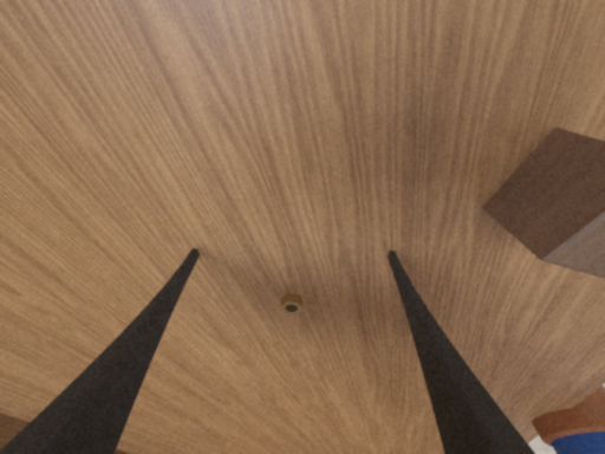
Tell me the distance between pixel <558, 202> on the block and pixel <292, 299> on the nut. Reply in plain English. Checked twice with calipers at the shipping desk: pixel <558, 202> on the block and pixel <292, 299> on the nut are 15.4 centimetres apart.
15.4 centimetres
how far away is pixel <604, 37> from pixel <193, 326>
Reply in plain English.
It comes to 30 centimetres.
